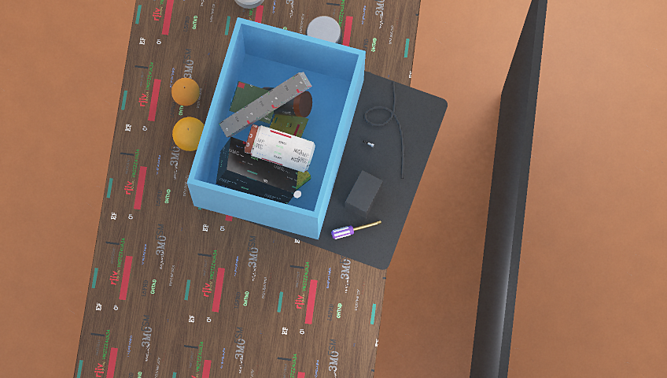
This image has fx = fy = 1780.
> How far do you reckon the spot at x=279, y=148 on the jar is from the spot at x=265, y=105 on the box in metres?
about 0.1 m
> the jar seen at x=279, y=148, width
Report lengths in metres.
about 0.07 m
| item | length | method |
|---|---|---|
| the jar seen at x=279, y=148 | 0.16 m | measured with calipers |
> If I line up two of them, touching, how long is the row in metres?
0.32 m
